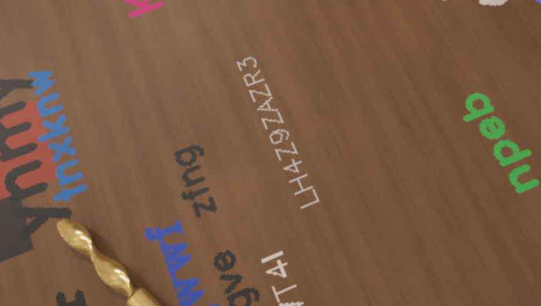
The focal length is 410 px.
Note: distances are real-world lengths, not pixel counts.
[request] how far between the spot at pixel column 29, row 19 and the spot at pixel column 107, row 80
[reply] Roughly 0.047 meters.
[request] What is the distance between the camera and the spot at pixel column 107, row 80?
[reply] 0.17 meters, roughly.
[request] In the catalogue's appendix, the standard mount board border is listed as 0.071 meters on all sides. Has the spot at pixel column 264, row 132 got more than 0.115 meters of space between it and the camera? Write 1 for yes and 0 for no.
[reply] 1
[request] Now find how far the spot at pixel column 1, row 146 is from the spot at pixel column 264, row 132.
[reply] Straight line: 0.105 meters.
